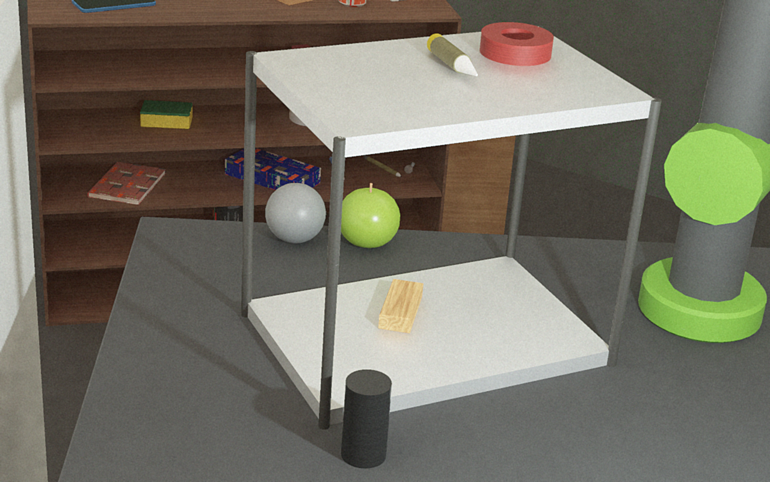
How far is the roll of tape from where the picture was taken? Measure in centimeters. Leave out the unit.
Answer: 124.3
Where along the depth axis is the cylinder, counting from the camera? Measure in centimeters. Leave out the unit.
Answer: 112.5
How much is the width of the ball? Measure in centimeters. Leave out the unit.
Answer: 6.5
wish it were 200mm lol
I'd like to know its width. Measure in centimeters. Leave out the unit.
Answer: 6.5
